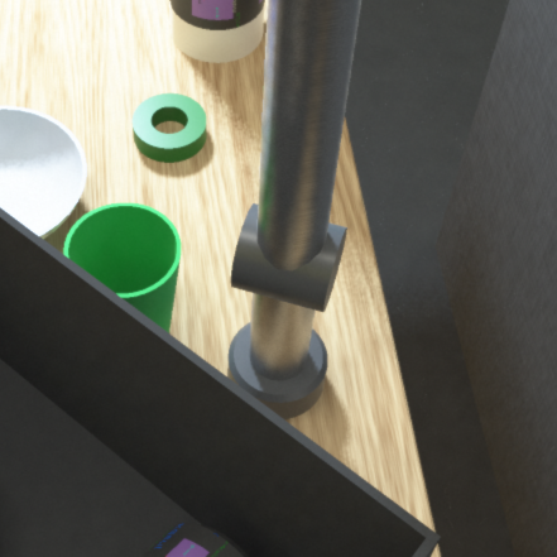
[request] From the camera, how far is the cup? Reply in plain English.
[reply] The distance from the camera to the cup is 774 mm.
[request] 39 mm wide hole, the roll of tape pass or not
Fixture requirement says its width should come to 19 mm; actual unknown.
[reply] nope
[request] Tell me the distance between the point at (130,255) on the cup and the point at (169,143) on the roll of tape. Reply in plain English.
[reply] As the crow flies, the point at (130,255) on the cup to the point at (169,143) on the roll of tape is 155 mm.
